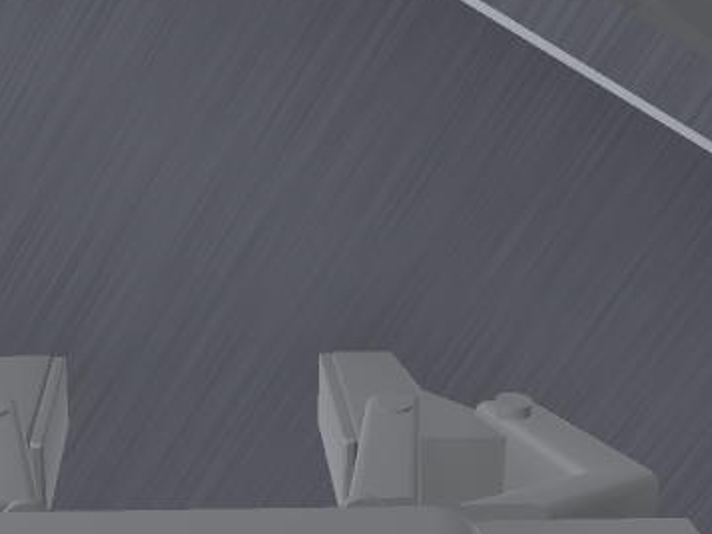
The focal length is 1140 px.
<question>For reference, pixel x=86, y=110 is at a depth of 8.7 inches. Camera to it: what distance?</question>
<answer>8.7 inches</answer>
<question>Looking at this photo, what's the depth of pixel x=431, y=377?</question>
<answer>around 9.8 inches</answer>
